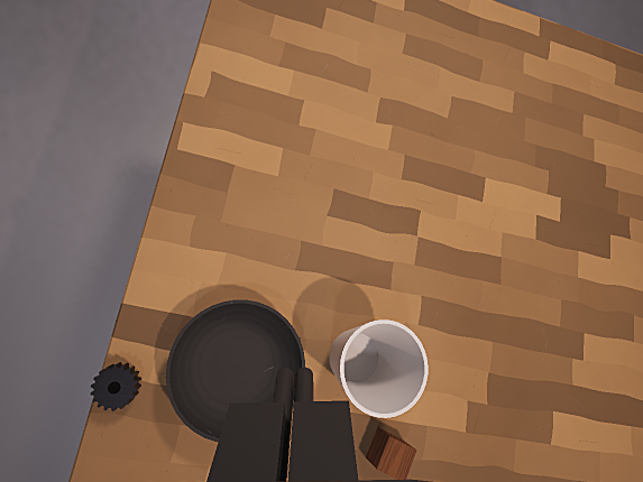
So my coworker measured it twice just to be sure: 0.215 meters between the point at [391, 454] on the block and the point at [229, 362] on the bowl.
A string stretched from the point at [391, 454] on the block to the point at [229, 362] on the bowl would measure 0.215 meters.
